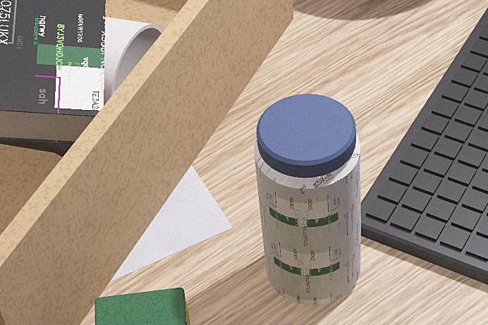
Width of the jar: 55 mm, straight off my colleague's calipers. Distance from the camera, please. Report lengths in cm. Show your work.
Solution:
Real span: about 5.5 cm (given)
Endpoints: (259, 199), (360, 199)
Span in the image = 360 - 259 = 101 px
Focal length: about 1160 px
Distance = focal length * real span / span in the image = 1160 * 5.5 / 101 = 63.2 cm
